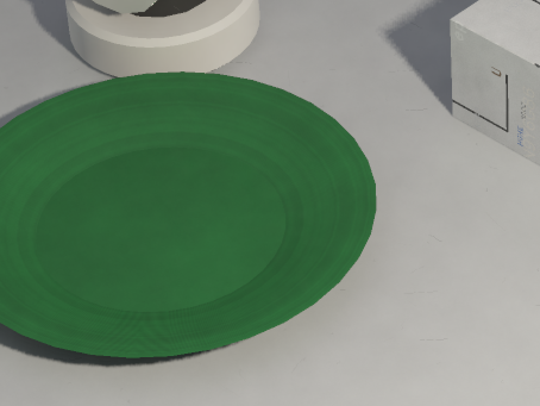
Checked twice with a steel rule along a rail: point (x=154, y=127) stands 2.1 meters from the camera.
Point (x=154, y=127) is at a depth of 2.1 meters.
